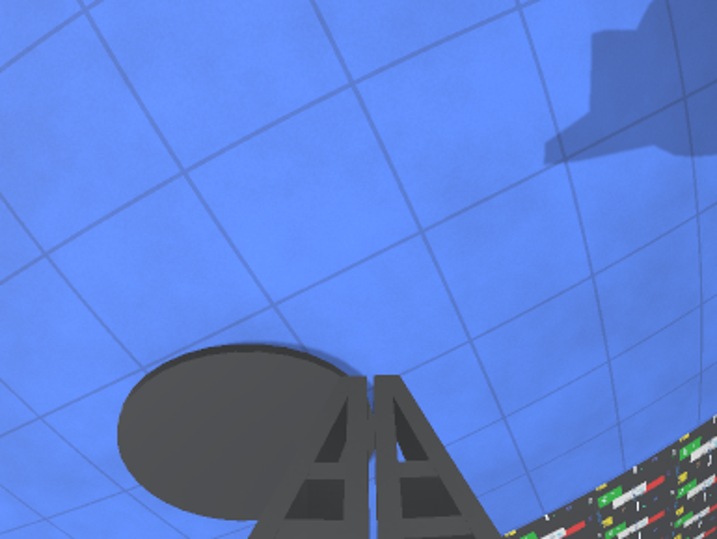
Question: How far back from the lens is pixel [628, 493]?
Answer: 184 cm

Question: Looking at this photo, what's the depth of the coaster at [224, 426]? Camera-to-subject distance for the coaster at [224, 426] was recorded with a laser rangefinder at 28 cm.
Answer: 28 cm

